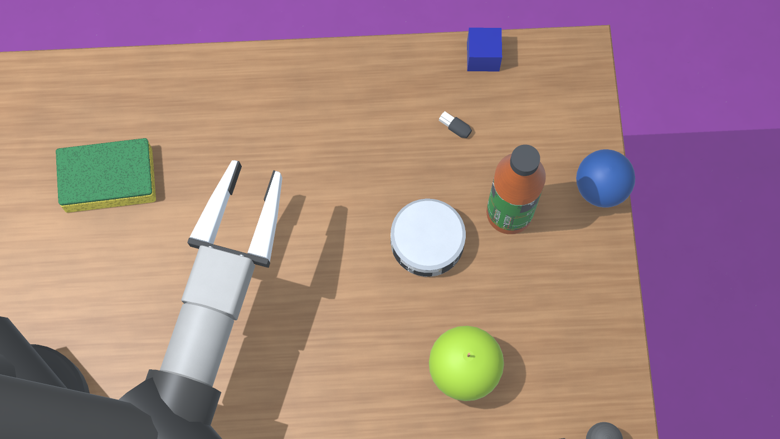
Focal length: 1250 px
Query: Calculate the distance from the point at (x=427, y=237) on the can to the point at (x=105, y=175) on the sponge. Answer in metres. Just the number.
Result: 0.38
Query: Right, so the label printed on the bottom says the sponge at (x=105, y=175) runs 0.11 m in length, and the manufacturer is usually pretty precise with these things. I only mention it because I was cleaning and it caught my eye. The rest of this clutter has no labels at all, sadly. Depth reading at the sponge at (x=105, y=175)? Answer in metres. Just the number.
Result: 1.44
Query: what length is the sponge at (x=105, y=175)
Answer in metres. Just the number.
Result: 0.11
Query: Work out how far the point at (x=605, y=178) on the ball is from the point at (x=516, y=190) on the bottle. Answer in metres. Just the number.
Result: 0.14
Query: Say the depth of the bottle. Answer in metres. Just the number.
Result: 1.33
